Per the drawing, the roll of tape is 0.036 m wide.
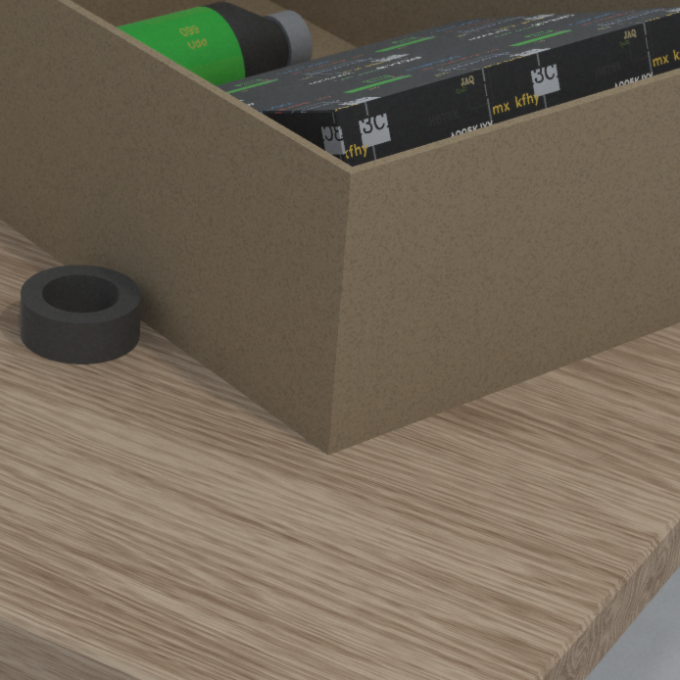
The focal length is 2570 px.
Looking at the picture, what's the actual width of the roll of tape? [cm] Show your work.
Actual size = 3.6 cm (given)
No estimate is needed, so the answer is 3.6 cm.
